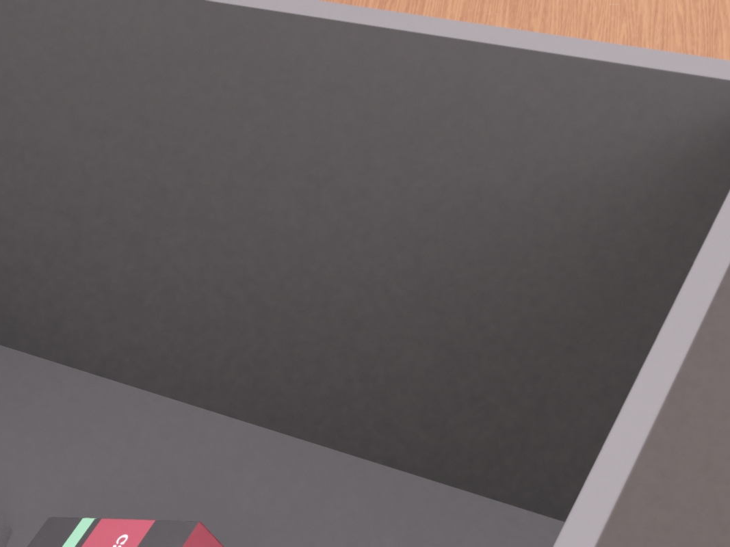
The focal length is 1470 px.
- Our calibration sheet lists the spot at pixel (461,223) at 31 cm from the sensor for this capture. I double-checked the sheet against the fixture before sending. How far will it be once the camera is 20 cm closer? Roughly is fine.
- That would be 11 cm.
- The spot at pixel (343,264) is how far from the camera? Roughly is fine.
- 34 cm.
